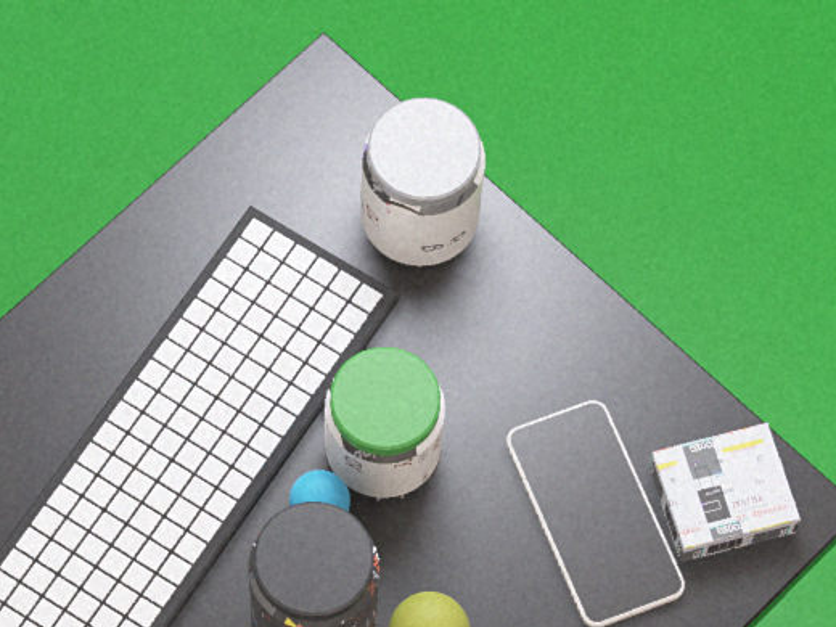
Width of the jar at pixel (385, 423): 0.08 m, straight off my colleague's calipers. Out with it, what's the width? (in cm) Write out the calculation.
True size ~ 8.0 cm (as stated)
No estimate is needed, so the answer is 8.0 cm.
